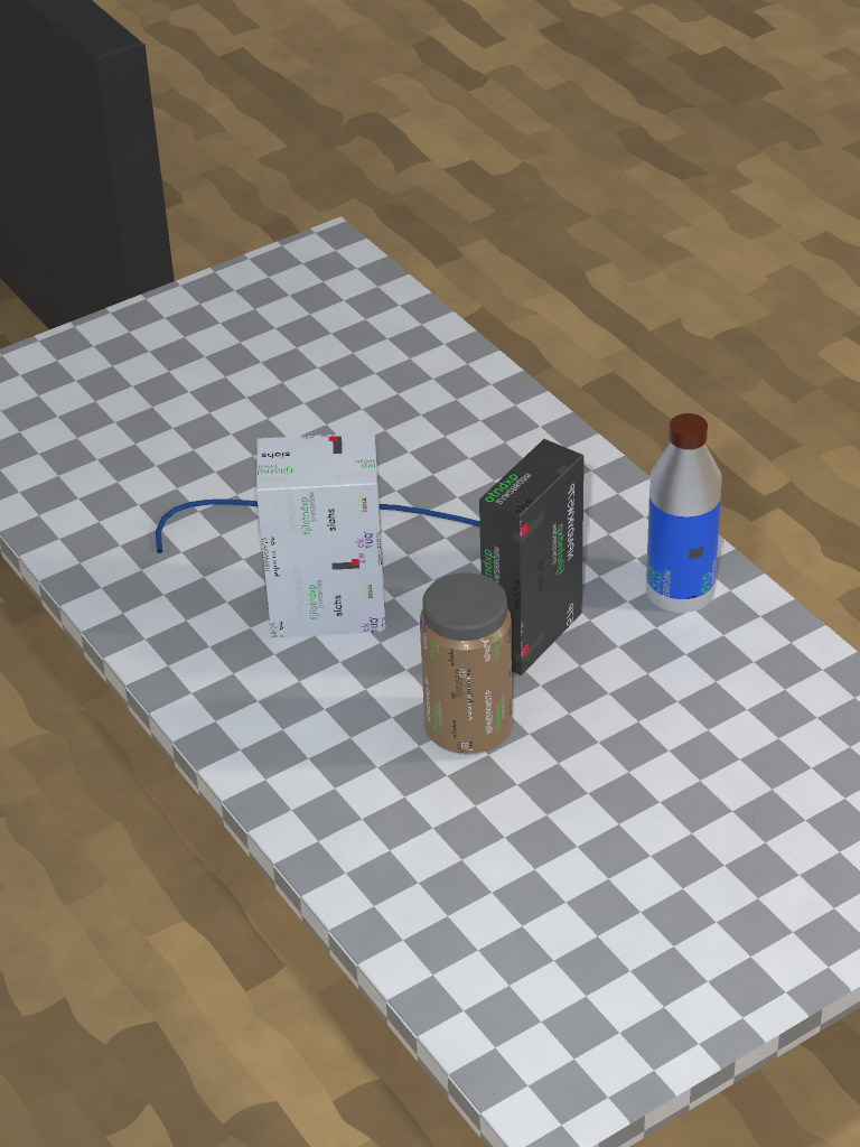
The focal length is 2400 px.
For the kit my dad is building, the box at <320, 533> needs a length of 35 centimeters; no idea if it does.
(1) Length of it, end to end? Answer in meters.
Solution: I'd say 0.17 m.
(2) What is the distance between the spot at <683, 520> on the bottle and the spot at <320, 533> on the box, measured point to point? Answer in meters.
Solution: They're about 0.29 m apart.
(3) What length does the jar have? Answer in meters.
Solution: It measures roughly 0.15 m.
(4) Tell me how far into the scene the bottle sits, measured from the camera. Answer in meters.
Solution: Depth: 1.92 m.
